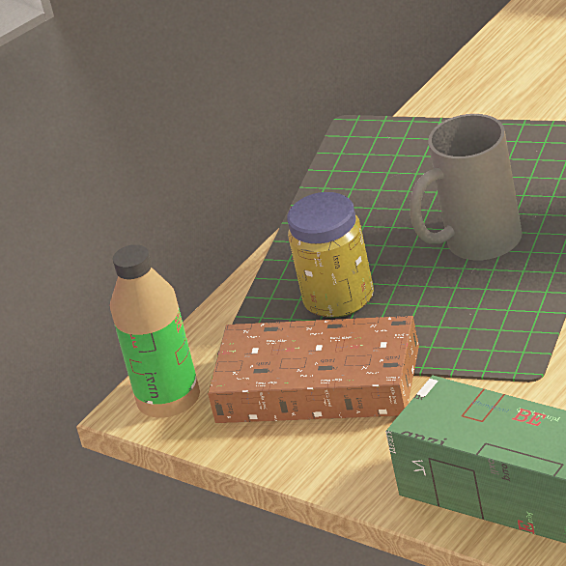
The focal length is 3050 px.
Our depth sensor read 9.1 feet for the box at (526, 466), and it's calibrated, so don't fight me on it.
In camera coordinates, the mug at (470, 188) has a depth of 10.2 feet.
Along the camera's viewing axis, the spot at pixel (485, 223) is 10.3 feet out.
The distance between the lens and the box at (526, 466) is 9.1 feet.
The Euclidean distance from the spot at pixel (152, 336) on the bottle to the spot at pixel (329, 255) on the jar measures 0.7 feet.
